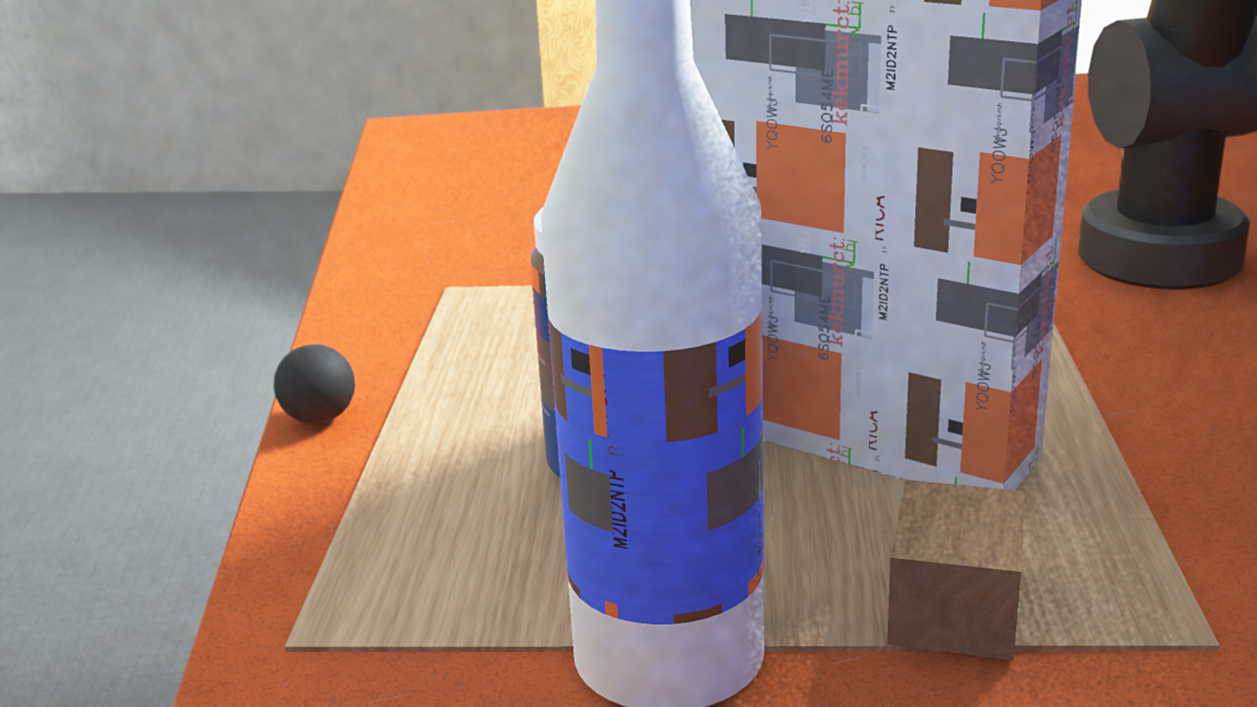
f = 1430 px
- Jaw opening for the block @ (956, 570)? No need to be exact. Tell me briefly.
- 5 centimetres
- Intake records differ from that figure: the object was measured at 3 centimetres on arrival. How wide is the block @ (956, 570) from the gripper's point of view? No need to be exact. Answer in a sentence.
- The stated value is 3 centimetres.
